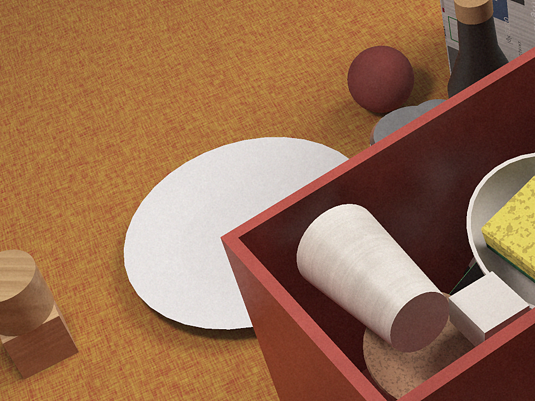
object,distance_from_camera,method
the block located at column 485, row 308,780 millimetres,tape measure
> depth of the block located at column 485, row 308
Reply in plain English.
No need to estimate: it's 780 millimetres.
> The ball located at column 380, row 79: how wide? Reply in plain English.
67 millimetres wide.
